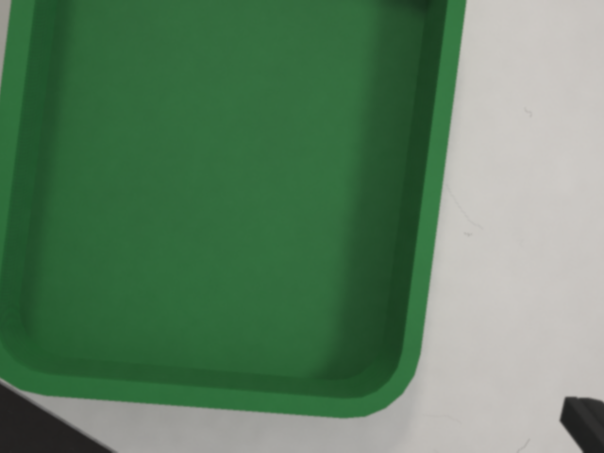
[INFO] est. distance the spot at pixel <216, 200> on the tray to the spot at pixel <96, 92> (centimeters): 6.3
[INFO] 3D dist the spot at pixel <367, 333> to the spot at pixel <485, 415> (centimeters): 6.9
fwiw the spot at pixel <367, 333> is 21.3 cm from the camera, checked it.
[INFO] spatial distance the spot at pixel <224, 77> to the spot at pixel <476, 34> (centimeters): 10.5
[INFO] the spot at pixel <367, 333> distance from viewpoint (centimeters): 21.3
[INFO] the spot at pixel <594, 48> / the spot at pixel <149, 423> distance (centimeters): 23.8
